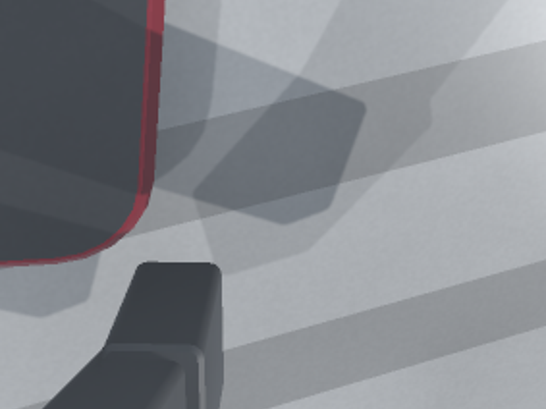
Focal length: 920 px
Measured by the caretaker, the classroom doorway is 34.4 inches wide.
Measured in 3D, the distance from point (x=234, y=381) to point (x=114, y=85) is 2 inches.
